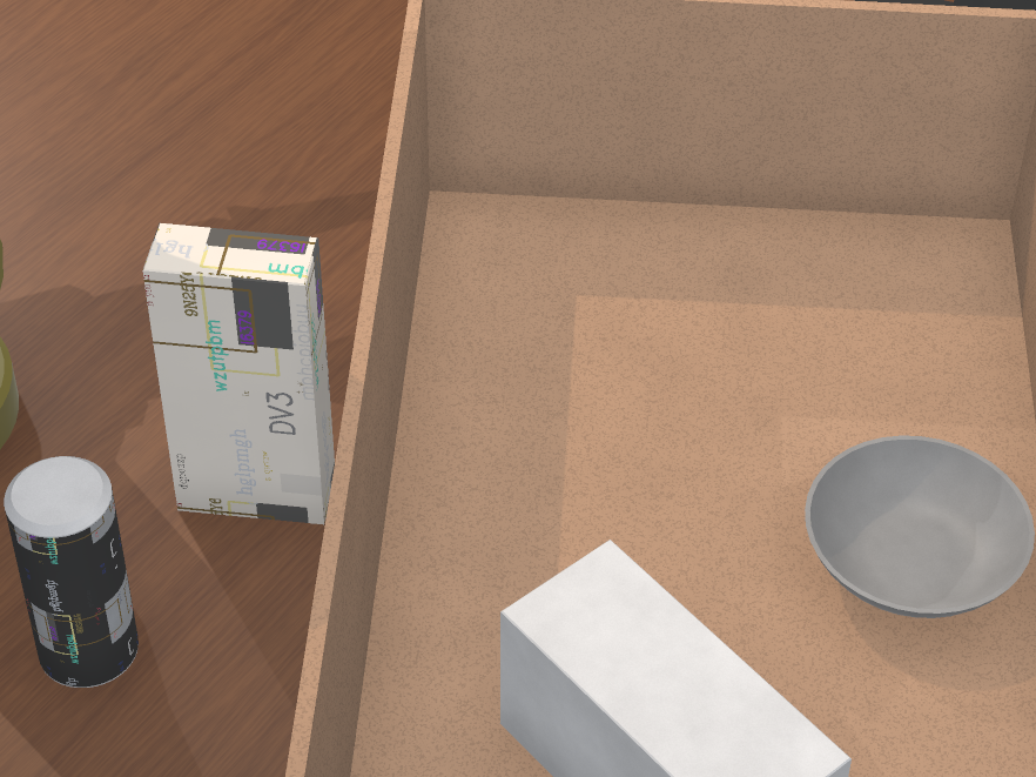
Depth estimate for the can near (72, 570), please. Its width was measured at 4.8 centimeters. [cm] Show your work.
Physical span ≈ 4.8 cm (your figure)
Edge pixels: (21, 582), (124, 561)
Apparent span = sqrt((124 - 21)^2 + (582 - 561)^2) = 105 px
Focal length ≈ 2340 px
Depth = focal length * physical span / apparent span = 2340 * 4.8 / 105 = 107.0 cm
